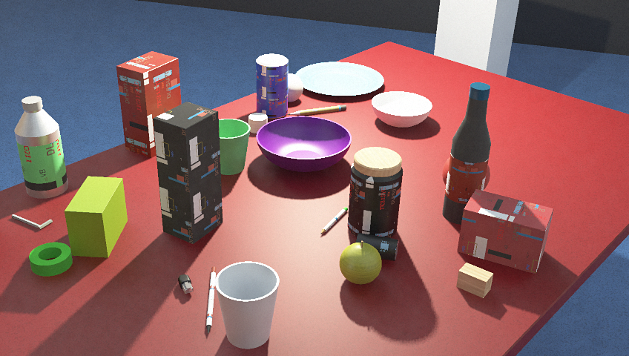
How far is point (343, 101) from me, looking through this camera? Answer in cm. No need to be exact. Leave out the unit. 159
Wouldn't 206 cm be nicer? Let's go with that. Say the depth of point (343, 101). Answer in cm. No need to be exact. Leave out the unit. 159
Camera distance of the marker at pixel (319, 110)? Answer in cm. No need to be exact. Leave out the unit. 152
